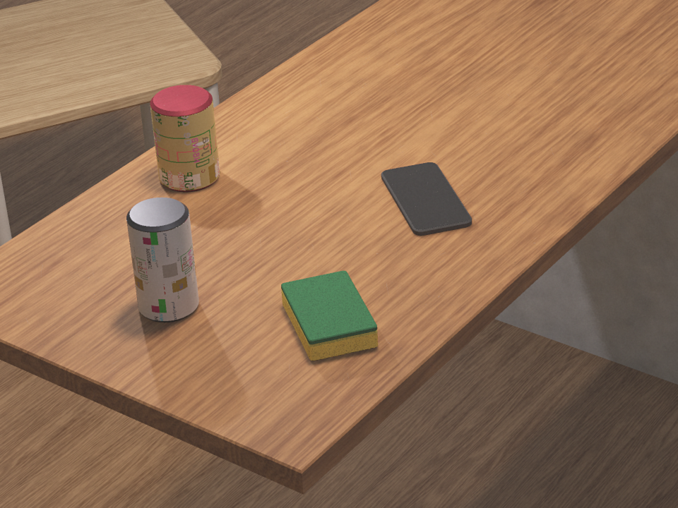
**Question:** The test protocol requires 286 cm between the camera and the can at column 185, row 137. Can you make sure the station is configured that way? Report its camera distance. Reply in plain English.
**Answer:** The can at column 185, row 137 sits 213 cm from the camera.

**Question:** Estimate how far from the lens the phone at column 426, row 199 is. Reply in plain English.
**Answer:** The camera is separated from the phone at column 426, row 199 by 212 cm.

